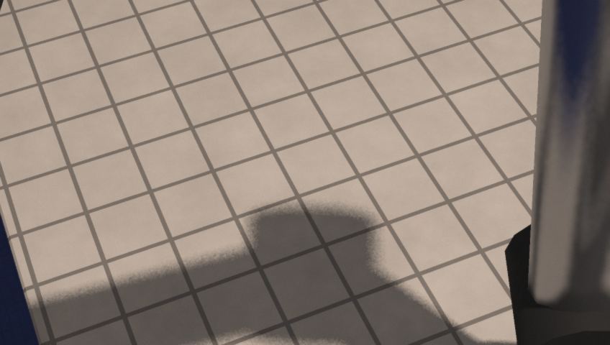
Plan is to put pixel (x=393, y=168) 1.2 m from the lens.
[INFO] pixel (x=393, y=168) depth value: 0.83 m
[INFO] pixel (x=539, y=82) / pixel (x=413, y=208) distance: 0.38 m
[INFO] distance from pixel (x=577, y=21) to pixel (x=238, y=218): 0.46 m
